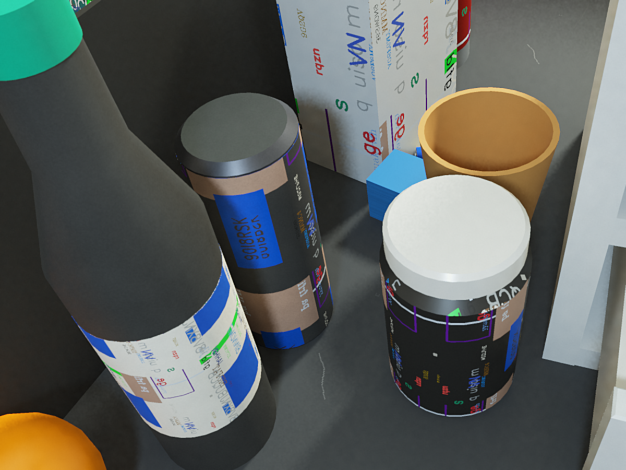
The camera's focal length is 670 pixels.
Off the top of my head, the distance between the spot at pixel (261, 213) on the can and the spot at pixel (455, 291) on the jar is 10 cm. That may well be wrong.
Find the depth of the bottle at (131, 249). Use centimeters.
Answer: 21.1 cm
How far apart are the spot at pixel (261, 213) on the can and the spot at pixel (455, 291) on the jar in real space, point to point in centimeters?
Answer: 8.6 cm
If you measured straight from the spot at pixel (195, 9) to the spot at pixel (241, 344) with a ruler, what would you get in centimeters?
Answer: 17.9 cm
